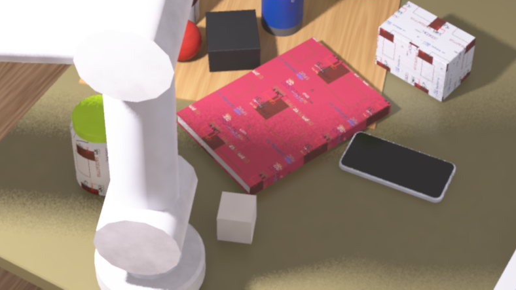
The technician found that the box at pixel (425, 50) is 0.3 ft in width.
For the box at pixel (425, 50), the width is 0.3 ft.
